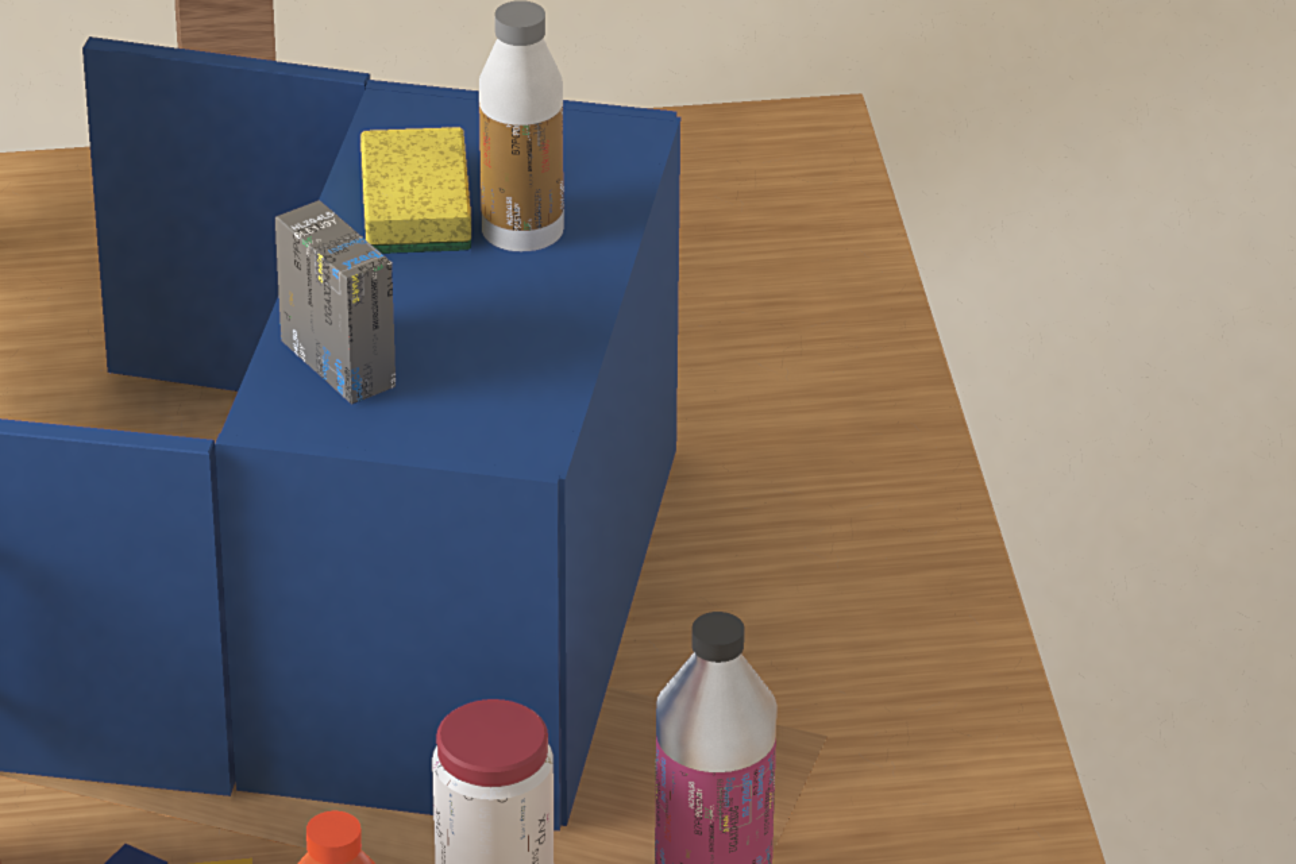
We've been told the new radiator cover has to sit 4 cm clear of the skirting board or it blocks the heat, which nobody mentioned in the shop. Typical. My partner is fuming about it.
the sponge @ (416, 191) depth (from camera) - 285 cm
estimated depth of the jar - 266 cm
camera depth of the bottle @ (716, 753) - 269 cm
